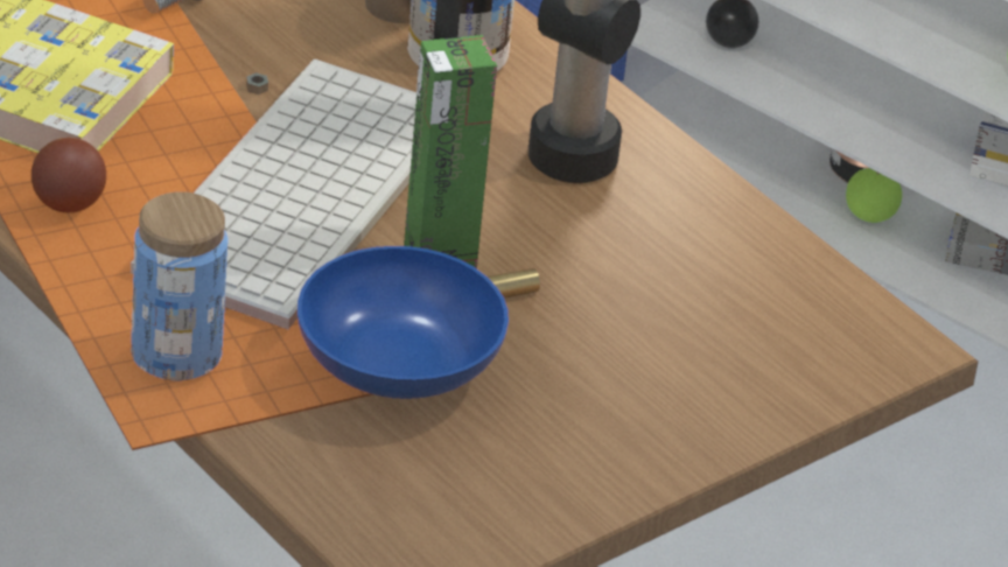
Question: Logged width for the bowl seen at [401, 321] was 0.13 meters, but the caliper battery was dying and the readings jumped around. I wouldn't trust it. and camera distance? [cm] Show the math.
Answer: Physical span: about 14.9 cm
Edges: (299, 322), (508, 322)
Span in the image = 508 - 299 = 209 px
Focal length: about 3850 px
Distance from the camera = focal length * physical span / span in the image = 3850 * 14.9 / 209 = 274.5 cm
